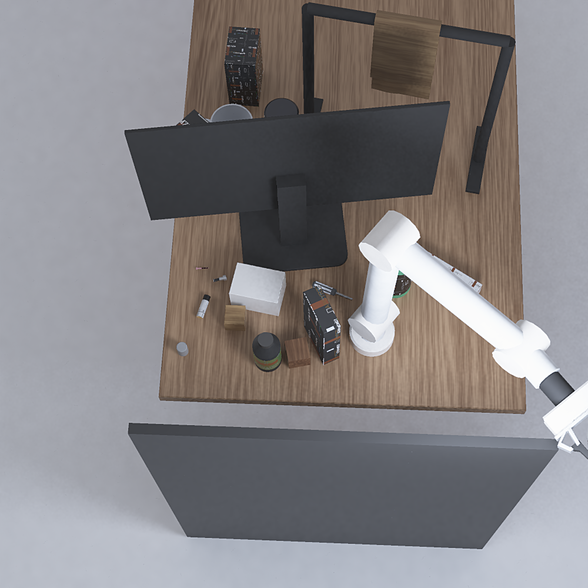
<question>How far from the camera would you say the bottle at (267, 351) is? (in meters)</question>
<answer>2.3 m.</answer>
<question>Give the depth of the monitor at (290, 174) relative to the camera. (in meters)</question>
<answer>2.24 m from the camera.</answer>
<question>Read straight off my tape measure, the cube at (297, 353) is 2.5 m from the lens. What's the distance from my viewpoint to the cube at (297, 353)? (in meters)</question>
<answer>2.5 m from the camera.</answer>
